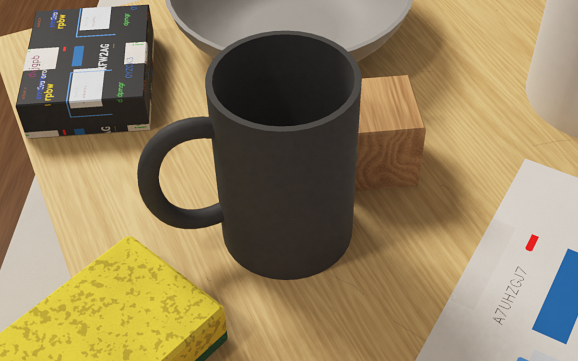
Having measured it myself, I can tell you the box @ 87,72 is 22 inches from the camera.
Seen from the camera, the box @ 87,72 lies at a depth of 22 inches.
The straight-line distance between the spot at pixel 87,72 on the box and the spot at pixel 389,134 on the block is 8 inches.
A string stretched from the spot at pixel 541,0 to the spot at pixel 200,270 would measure 15 inches.
